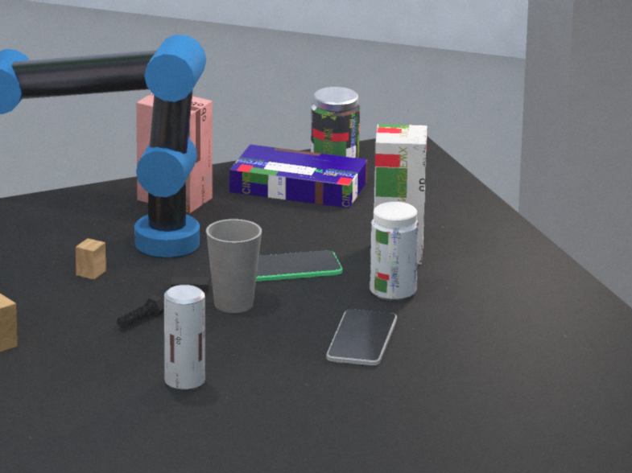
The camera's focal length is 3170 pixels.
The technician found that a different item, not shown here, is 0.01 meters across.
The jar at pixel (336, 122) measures 0.07 meters across.
